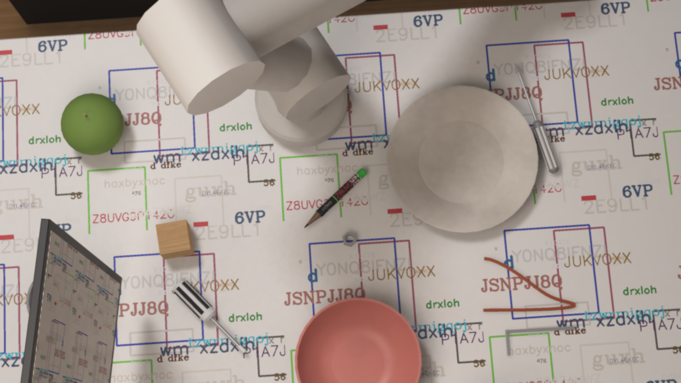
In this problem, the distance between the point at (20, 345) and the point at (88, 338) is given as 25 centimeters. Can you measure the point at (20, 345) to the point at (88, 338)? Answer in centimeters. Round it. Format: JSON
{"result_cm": 25}
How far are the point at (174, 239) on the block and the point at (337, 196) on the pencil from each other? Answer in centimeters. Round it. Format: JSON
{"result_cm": 20}
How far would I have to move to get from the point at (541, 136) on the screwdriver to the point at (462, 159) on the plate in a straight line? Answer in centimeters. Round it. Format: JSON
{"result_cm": 10}
